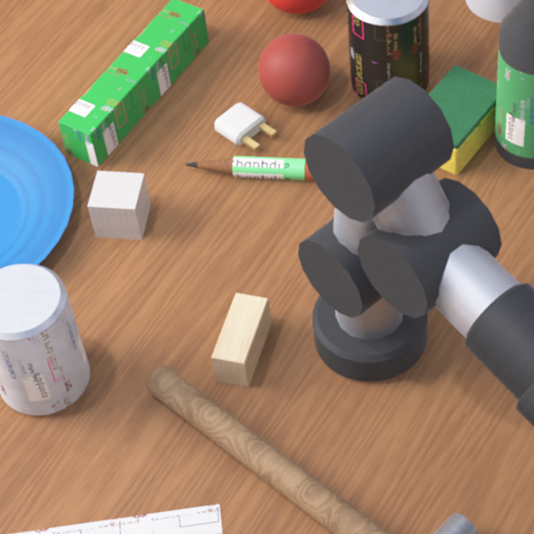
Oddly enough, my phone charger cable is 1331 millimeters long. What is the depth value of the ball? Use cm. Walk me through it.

Physical span ≈ 6.5 cm
Edge pixels: (258, 70), (330, 70)
Span in pixels = 330 - 258 = 72 px
Focal length ≈ 1560 px
Depth = focal length × physical span / span in pixels = 1560 × 6.5 / 72 = 140.8 cm
